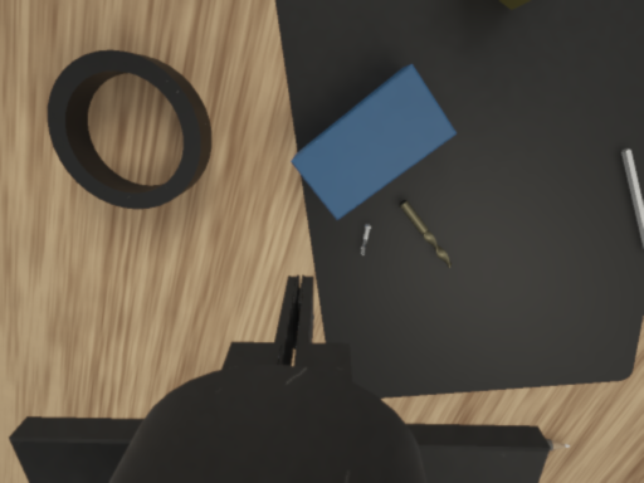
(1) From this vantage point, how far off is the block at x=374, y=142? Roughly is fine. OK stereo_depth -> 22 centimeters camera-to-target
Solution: 22 centimeters
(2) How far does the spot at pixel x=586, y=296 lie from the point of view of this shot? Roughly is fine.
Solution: ~29 centimeters
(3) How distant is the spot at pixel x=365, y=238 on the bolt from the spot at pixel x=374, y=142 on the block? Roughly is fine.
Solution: ~7 centimeters
